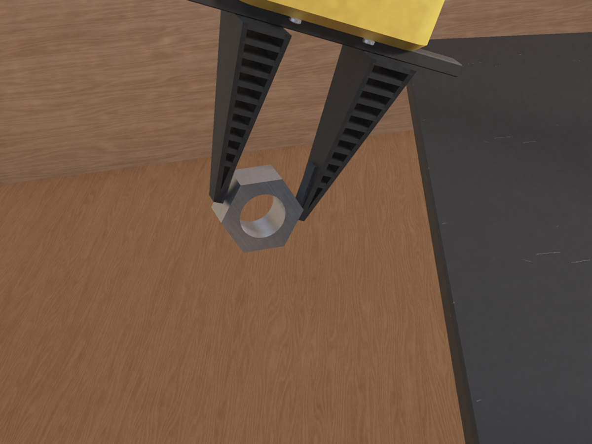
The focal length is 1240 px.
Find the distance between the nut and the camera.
21.4 inches

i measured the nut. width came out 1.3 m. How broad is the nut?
It looks closer to 1.3 inches, so I'd double-check that 1.3 m.

